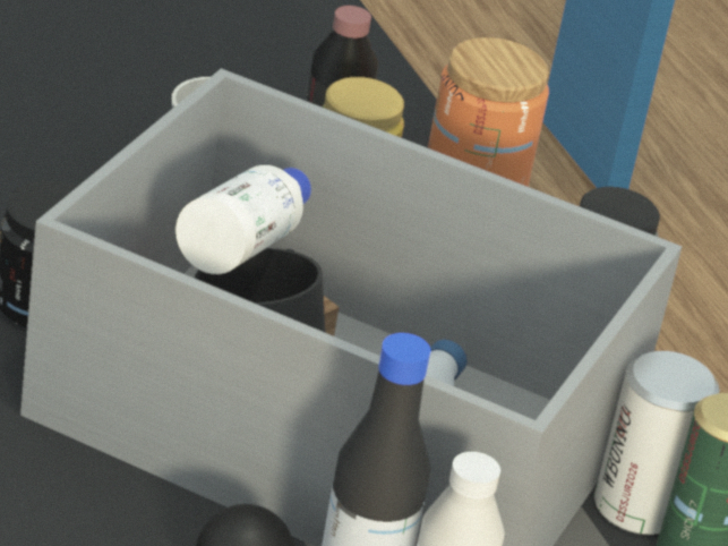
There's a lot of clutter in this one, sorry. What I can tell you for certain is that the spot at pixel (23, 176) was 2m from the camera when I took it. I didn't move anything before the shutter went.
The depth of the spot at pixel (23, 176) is 2m.
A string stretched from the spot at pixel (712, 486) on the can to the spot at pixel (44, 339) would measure 0.5m.
